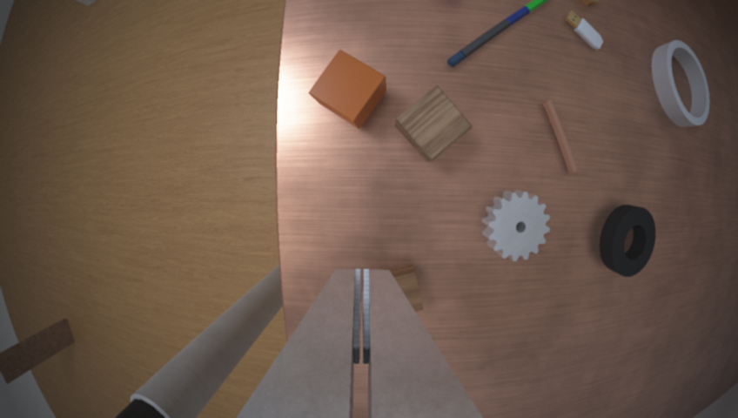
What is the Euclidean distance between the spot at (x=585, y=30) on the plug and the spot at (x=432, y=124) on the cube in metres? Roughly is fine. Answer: I get 0.18m.
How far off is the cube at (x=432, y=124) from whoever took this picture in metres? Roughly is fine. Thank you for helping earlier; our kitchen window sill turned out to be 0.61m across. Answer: 0.18m, roughly.
